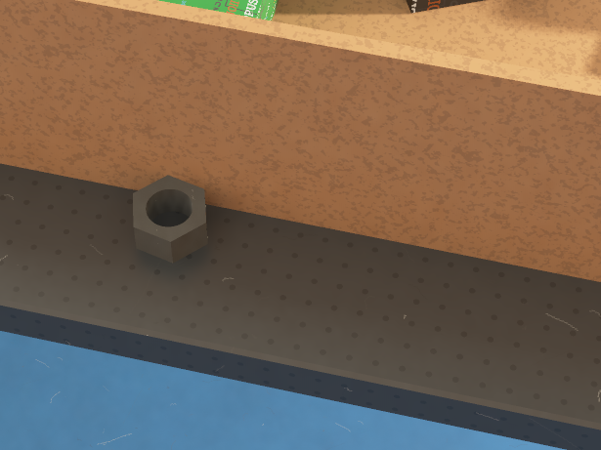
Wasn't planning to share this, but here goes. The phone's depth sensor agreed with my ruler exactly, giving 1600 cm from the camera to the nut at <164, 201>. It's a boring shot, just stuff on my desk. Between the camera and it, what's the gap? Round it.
1600 cm can't be right. It looks like about 62 cm.
